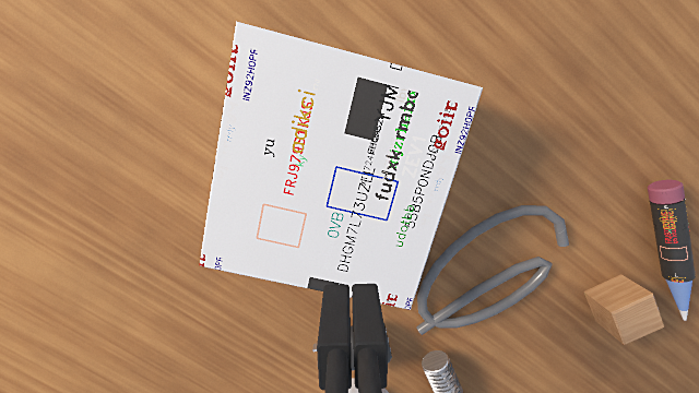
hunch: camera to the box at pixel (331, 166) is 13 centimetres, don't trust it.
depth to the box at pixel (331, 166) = 16.9 centimetres
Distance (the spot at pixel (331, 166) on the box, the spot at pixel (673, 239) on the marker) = 22.4 centimetres
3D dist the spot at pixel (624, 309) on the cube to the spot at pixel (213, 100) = 28.4 centimetres
